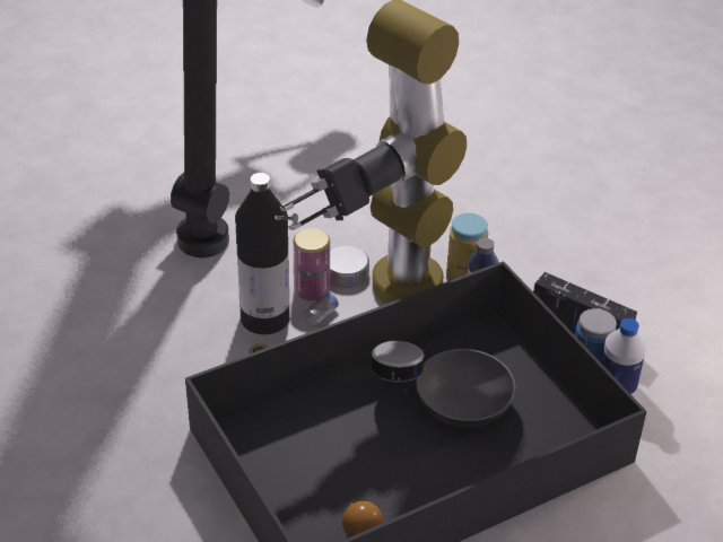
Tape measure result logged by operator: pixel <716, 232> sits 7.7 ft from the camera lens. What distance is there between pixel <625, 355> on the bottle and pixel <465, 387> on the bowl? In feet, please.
0.8 ft.

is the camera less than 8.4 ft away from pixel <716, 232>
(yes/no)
Yes.

